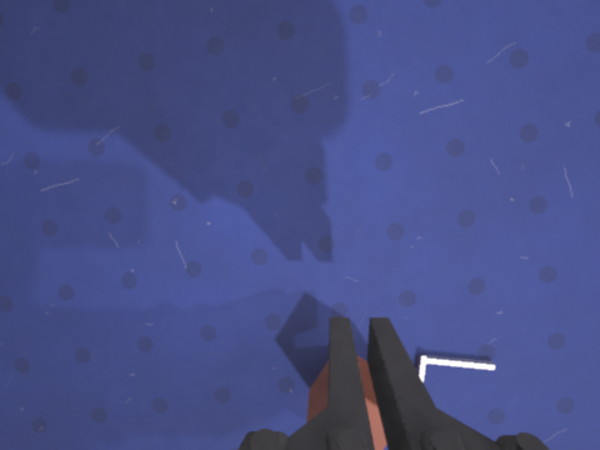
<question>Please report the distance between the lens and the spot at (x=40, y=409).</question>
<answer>150 millimetres</answer>
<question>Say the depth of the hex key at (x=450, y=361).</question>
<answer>129 millimetres</answer>
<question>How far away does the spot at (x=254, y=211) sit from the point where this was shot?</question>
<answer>133 millimetres</answer>
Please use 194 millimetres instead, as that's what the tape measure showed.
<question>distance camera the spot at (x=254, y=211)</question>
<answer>194 millimetres</answer>
